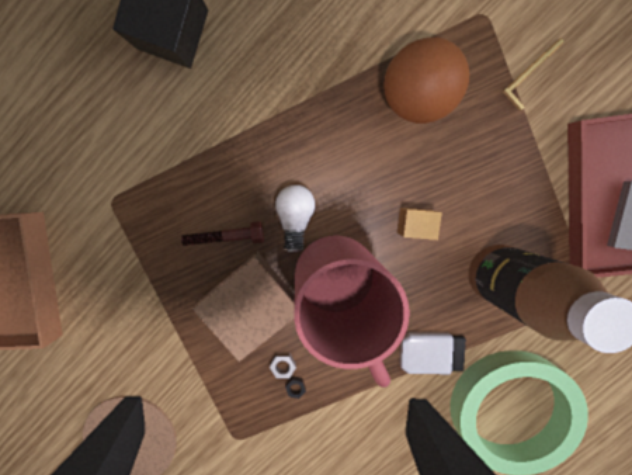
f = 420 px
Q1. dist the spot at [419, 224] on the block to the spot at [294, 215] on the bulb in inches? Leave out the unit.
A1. 3.8

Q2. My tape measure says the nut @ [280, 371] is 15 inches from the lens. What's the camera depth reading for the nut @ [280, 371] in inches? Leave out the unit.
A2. 15

